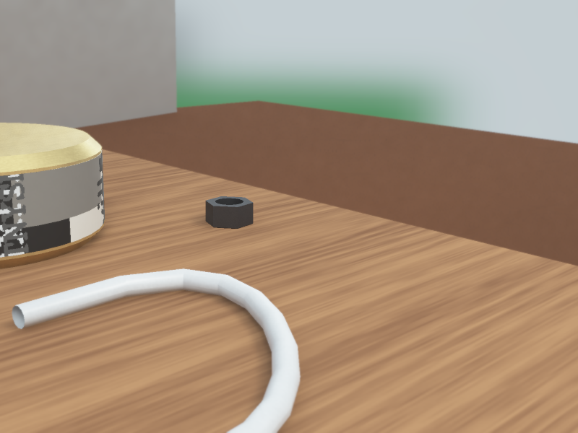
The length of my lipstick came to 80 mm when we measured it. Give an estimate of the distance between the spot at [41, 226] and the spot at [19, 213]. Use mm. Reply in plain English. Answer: Between the spot at [41, 226] and the spot at [19, 213], the distance is 8 mm.
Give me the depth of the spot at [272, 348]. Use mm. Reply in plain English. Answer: The distance between the lens and the spot at [272, 348] is 175 mm.
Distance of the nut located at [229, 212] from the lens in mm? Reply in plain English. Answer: Measured from the camera, the nut located at [229, 212] is 286 mm away.
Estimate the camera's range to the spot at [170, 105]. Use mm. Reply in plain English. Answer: The spot at [170, 105] sits 5526 mm from the camera.
